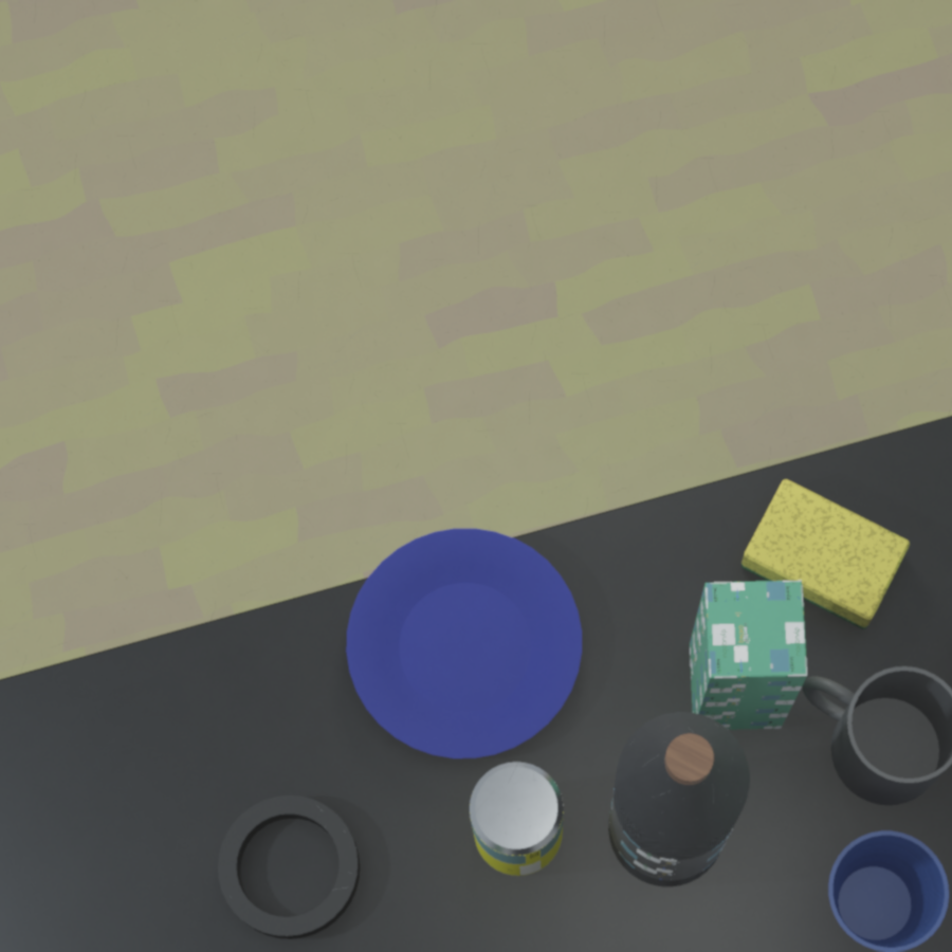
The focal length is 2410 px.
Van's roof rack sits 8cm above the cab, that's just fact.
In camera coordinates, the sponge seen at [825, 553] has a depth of 183cm.
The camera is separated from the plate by 185cm.
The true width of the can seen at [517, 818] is 6cm.
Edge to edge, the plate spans 18cm.
